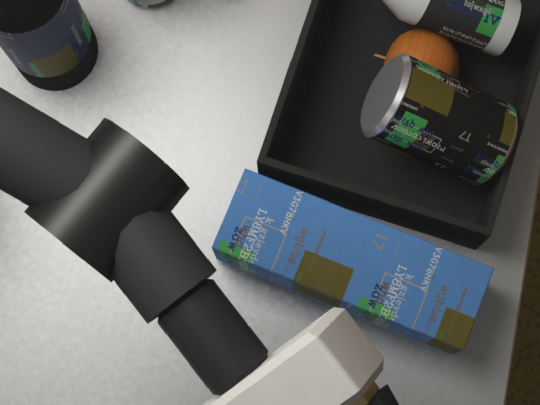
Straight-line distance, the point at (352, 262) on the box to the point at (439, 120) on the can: 134 mm.
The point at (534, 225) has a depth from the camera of 1906 mm.
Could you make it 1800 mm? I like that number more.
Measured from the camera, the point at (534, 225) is 1906 mm away.
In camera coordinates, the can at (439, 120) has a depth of 855 mm.
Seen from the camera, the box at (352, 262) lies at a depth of 882 mm.
